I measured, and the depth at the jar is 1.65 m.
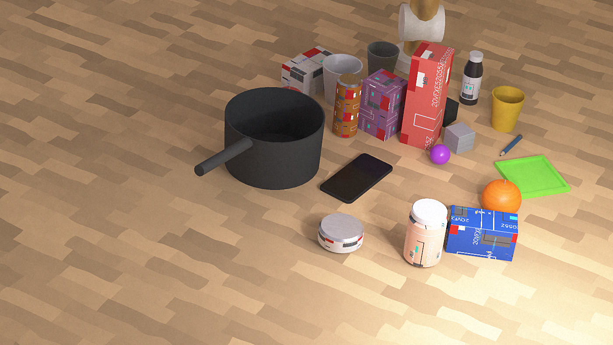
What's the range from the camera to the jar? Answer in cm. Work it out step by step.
Depth = 165.0 cm (given)
So the depth is 165.0 cm.
